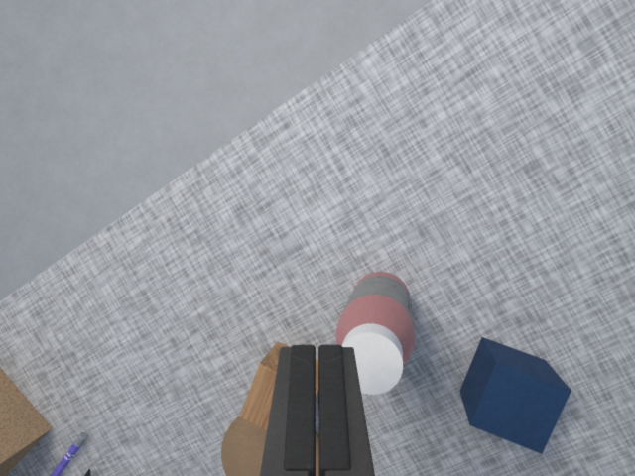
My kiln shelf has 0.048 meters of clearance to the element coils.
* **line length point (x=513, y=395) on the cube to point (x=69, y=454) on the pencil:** 0.373 meters
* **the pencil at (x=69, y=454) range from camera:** 0.362 meters
